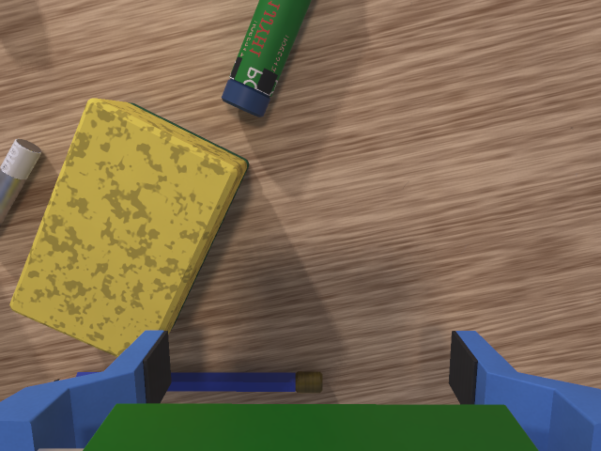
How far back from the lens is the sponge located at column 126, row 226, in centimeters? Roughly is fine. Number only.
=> 16
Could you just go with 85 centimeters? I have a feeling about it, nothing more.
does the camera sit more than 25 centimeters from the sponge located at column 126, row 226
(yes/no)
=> No.
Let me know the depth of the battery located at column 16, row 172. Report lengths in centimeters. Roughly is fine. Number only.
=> 19
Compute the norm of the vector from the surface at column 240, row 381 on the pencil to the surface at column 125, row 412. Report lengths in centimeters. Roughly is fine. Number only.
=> 12
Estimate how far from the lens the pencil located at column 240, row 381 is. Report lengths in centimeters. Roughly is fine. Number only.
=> 21
